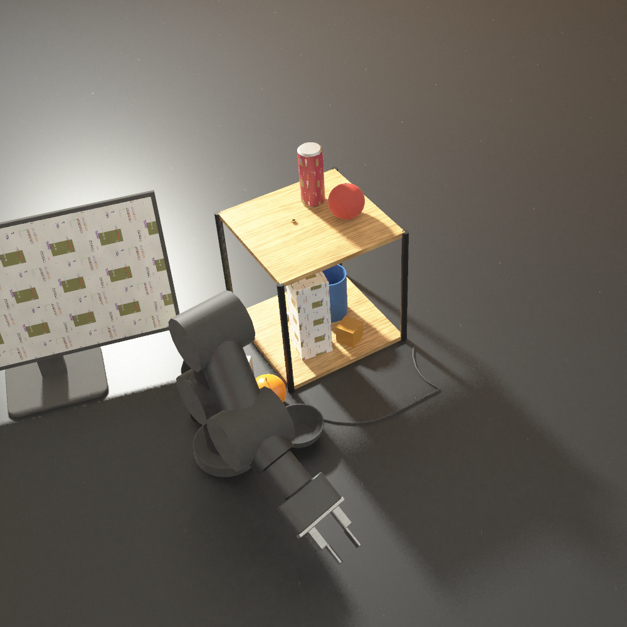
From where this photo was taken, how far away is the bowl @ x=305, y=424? 6.4 feet.
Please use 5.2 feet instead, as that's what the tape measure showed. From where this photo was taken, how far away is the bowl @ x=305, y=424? 5.2 feet.
